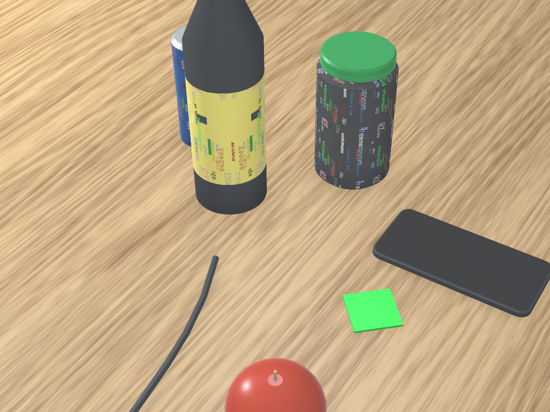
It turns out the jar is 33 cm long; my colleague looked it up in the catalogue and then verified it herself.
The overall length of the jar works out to 33 cm.
